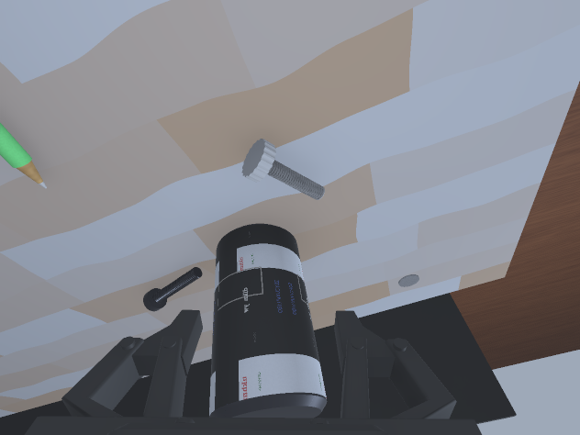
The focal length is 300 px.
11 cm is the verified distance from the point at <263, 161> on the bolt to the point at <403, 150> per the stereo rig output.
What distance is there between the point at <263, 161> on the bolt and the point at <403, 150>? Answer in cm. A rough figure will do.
11 cm
